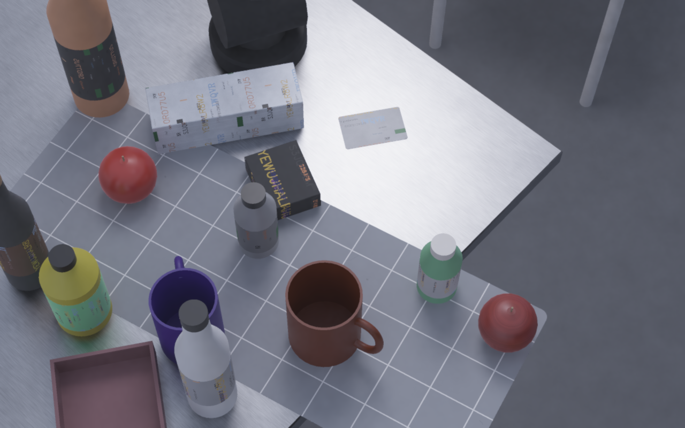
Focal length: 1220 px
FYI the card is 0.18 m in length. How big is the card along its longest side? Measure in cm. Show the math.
Real size = 18.0 cm, as given
No estimate is needed, so the answer is 18.0 cm.
